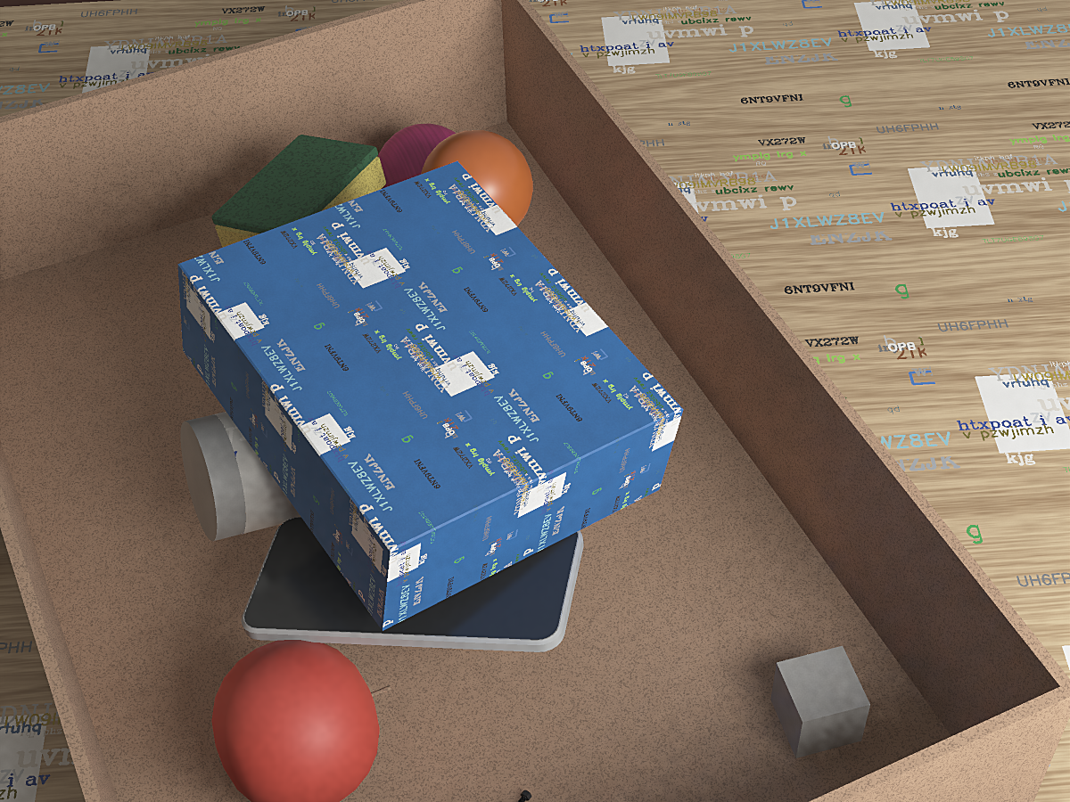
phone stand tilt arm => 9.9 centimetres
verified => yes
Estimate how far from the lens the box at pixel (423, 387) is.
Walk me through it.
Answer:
Actual size ~ 17.4 cm
Opposite edges: (274, 479), (560, 275)
Size in pixels = sqrt((560 - 274)**2 + (479 - 275)**2) = 351 px
Focal length ~ 1640 px
Distance = focal length * actual size / size in pixels = 1640 * 17.4 / 351 = 81.3 cm
